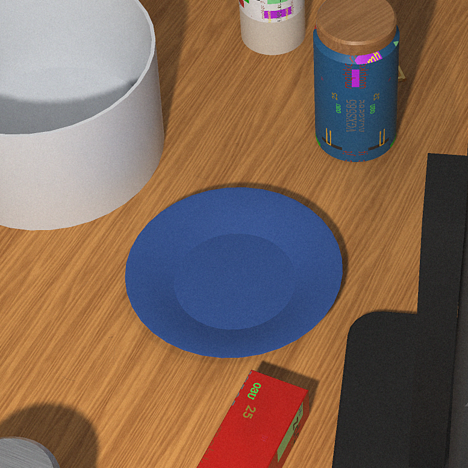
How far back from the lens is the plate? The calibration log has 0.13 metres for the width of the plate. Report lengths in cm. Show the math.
Real size ≈ 13.0 cm (your figure)
Opposite edges: (125, 272), (342, 272)
Apparent size = 342 - 125 = 217 px
Focal length ≈ 1530 px
Depth = focal length × real size / apparent size = 1530 × 13.0 / 217 = 91.7 cm
